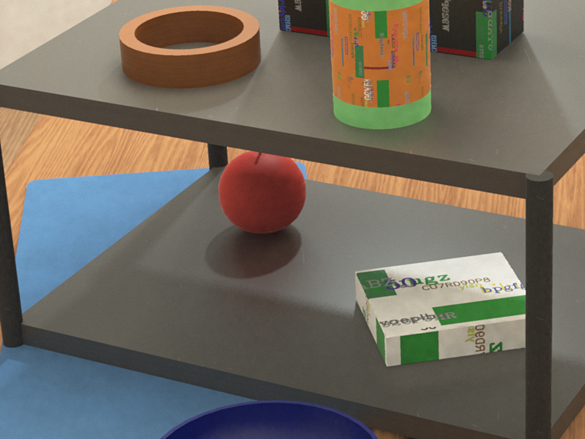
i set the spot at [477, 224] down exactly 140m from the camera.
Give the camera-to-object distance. That 140m doesn't fit this picture. I'd estimate 1.55m.
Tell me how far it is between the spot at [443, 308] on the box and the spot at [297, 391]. Around 0.12m, point to point.
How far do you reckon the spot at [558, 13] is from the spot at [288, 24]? Estimated: 0.2m.
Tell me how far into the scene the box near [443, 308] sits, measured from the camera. I'd say 1.38m.
